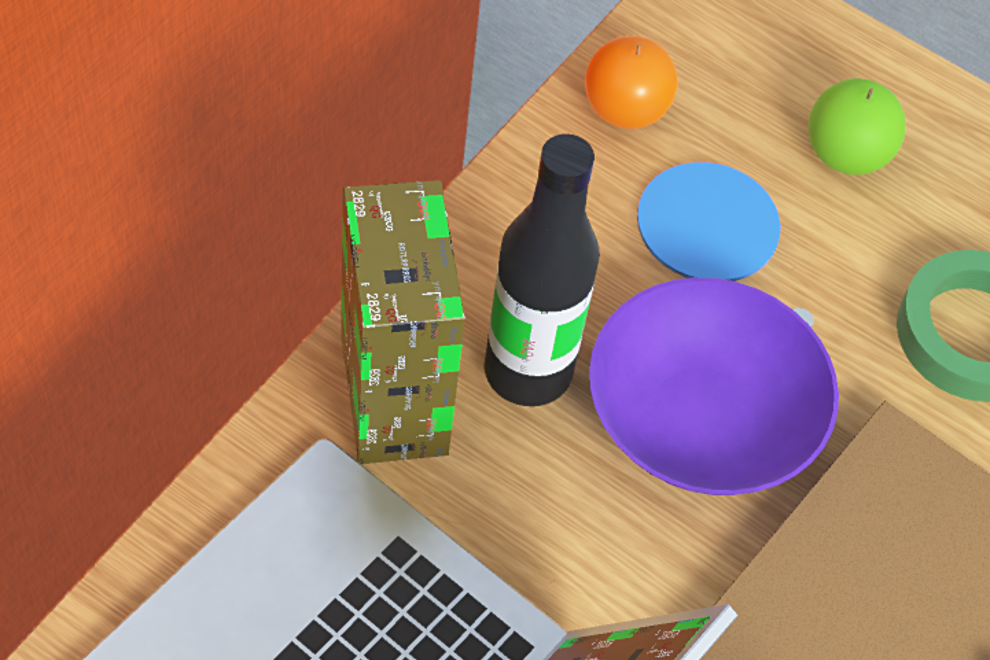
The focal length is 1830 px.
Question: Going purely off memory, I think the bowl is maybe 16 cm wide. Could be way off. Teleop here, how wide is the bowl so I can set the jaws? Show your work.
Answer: Depth ~ 118.9 cm
Edges: (602, 330), (826, 442)
Size in the image = sqrt((826 - 602)**2 + (442 - 330)**2) = 250 px
Actual size = depth * size in the image / focal length = 118.9 * 250 / 1830 = 16.2 cm
